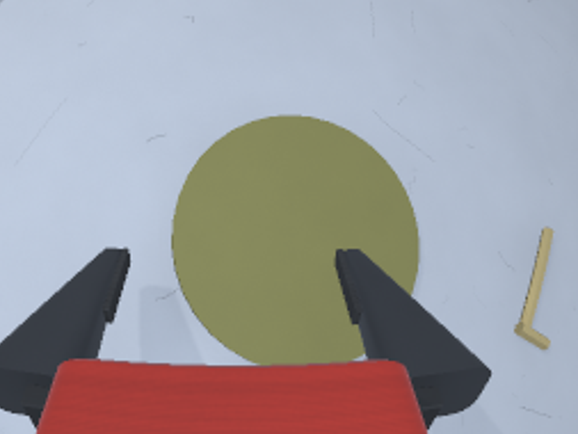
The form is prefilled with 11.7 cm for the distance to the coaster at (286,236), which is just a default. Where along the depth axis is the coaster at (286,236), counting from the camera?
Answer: 16 cm
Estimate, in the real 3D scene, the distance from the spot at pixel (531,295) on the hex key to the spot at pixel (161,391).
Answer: 18.6 cm
